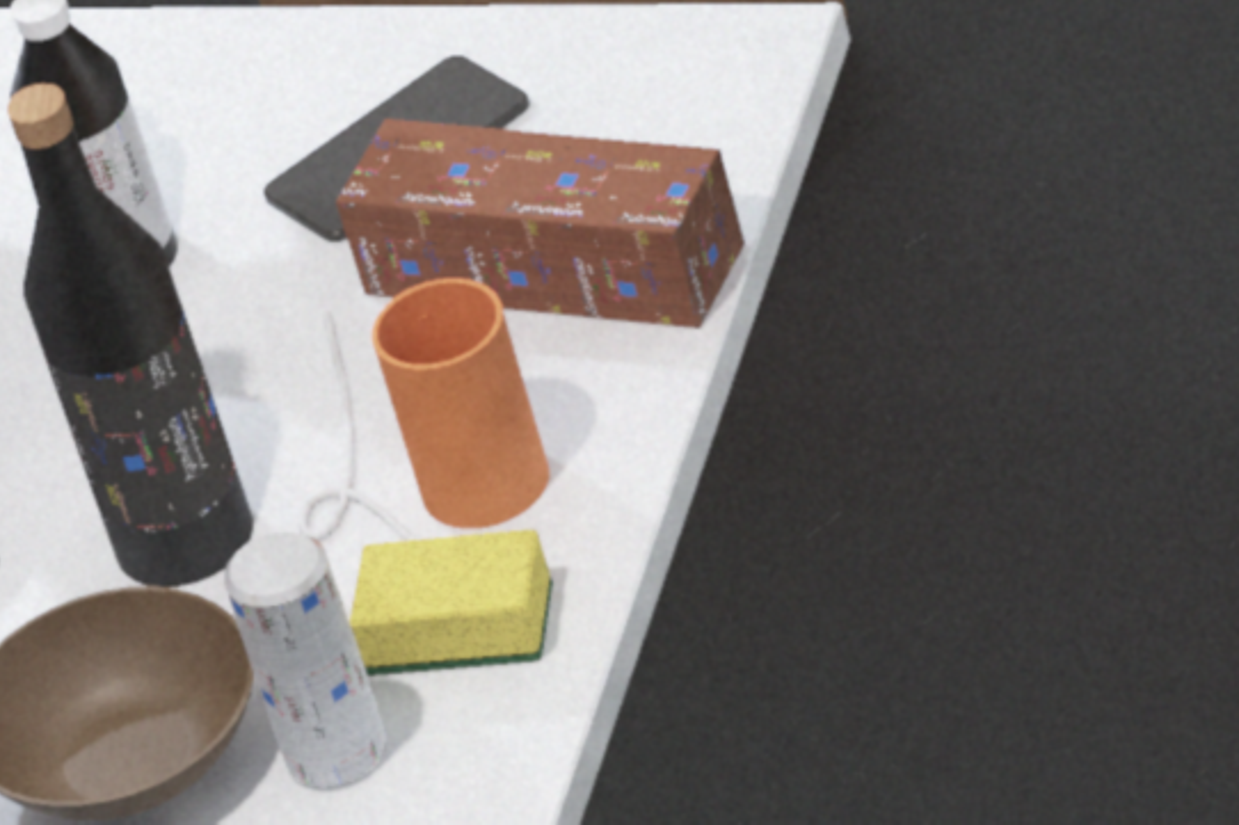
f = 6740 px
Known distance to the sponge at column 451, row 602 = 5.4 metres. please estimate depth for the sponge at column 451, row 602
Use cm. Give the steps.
Distance from the camera ~ 540.0 cm (from the question)
So the depth is 540.0 cm.
